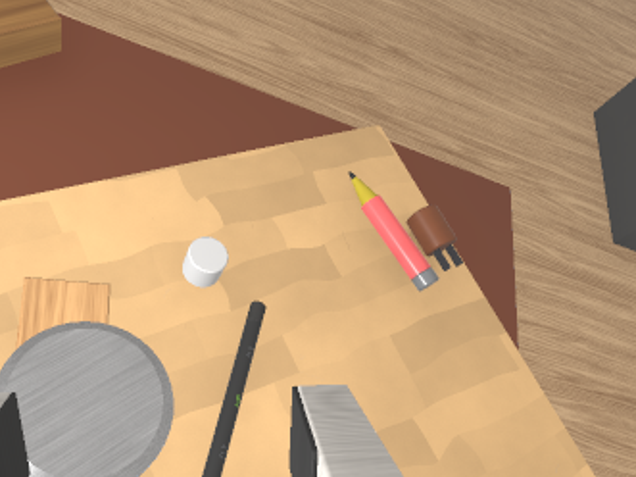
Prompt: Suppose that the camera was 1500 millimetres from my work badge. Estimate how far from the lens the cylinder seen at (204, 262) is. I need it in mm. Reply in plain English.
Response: Its depth is about 307 millimetres.

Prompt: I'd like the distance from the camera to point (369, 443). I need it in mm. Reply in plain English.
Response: Maybe 73 millimetres.

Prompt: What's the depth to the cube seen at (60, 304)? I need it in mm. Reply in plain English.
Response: It's 238 millimetres away.

